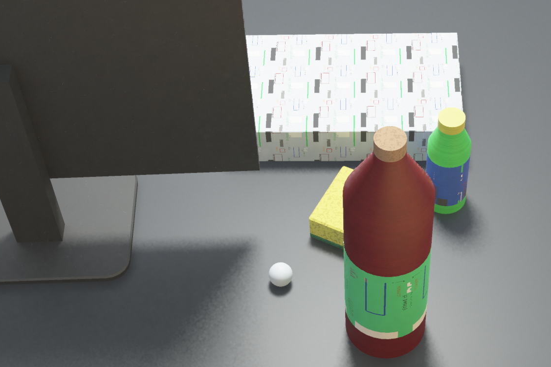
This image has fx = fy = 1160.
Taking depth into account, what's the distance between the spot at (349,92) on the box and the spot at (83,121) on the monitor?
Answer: 35.6cm
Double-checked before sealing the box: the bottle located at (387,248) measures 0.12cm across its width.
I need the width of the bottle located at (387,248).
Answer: Roughly 8.5cm. The 0.12cm figure must have the wrong number or unit.
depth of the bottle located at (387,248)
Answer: 110.5cm
